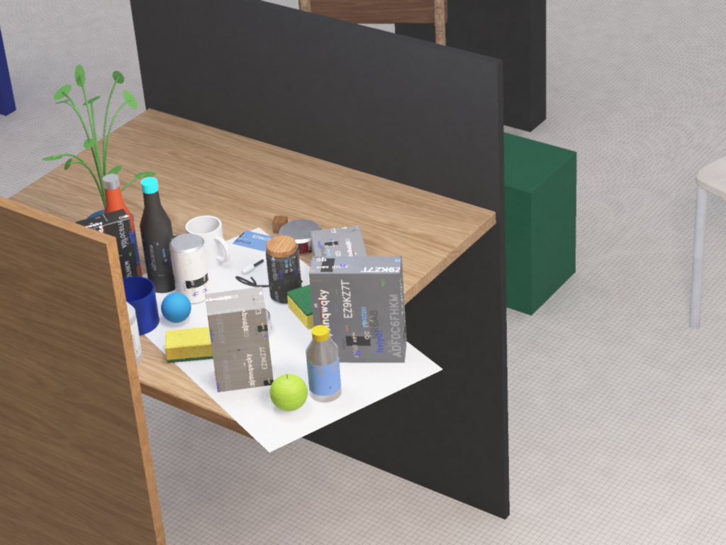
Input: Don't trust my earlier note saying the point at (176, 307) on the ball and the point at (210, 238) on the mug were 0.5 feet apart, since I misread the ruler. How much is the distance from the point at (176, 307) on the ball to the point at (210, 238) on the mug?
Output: 0.7 feet
